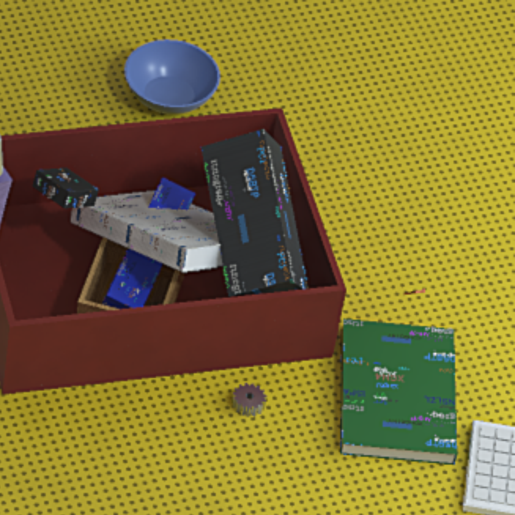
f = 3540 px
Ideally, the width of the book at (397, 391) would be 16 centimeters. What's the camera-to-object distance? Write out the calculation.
Physical size ≈ 13.4 cm
Edge pixels: (340, 391), (454, 391)
Size in pixels = 454 - 340 = 114 px
Distance from the camera = focal length × physical size / size in pixels = 3540 × 13.4 / 114 = 416.1 cm
